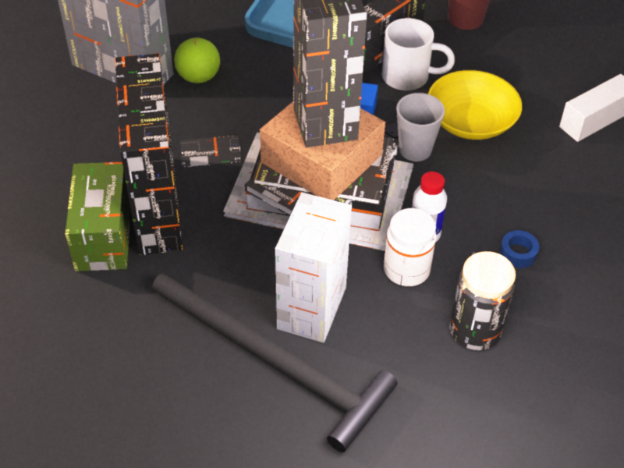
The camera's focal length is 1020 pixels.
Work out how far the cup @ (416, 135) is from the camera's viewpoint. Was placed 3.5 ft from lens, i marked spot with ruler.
Depth: 3.5 ft.
